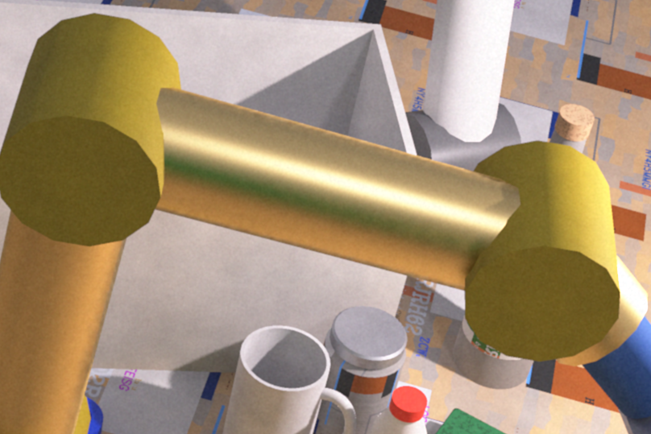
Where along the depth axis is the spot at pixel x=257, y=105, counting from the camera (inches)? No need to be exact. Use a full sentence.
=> The spot at pixel x=257, y=105 sits 69 inches from the camera.
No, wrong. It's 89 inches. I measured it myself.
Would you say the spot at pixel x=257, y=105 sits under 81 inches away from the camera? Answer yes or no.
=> no
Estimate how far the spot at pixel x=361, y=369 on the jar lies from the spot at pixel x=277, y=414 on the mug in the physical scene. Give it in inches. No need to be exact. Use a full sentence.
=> The spot at pixel x=277, y=414 on the mug and the spot at pixel x=361, y=369 on the jar are 4 inches apart.
